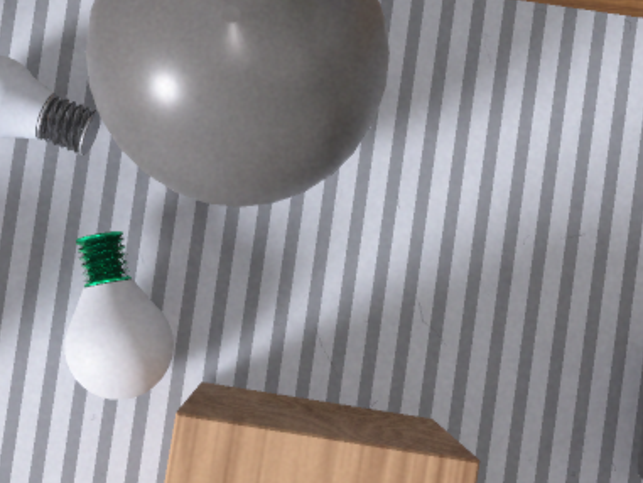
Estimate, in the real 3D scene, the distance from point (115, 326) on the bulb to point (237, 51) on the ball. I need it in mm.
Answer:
74 millimetres.
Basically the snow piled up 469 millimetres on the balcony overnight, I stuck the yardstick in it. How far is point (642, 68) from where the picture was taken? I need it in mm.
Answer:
252 millimetres.
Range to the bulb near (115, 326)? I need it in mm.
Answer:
218 millimetres.
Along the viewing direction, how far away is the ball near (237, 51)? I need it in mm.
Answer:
181 millimetres.
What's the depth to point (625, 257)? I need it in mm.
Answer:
249 millimetres.
